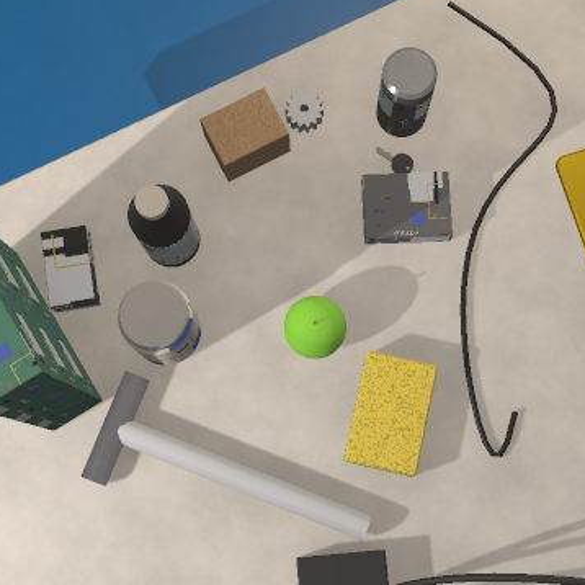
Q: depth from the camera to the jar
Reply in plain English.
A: The jar is at a depth of 114 centimeters.
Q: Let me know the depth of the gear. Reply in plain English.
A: The camera depth at the gear is 129 centimeters.
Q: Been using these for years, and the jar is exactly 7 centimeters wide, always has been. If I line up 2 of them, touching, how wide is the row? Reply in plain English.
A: That would be 14 centimeters.
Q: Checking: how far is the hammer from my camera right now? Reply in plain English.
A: Along the camera's viewing axis, the hammer is 127 centimeters out.
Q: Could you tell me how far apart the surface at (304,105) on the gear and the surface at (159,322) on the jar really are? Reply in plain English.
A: The 3D distance between the surface at (304,105) on the gear and the surface at (159,322) on the jar comes to 31 centimeters.
